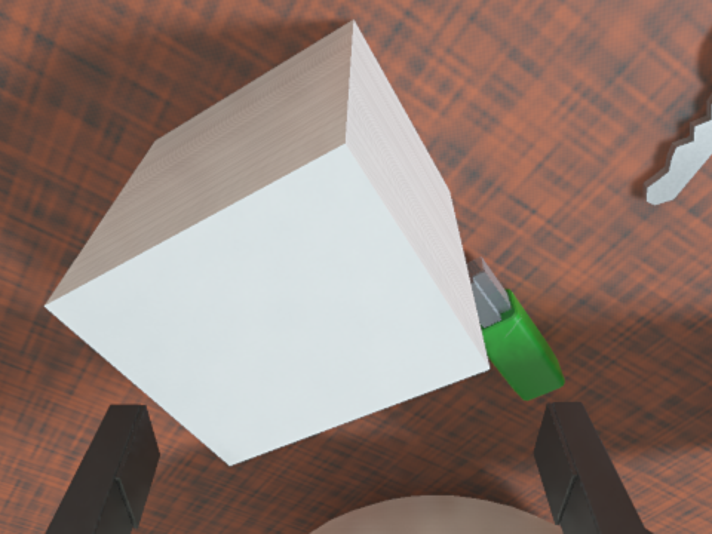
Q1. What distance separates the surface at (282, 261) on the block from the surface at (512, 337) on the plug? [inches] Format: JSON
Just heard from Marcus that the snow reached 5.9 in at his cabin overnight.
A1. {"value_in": 3.5}

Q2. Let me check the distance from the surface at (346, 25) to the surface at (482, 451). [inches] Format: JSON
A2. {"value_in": 5.8}

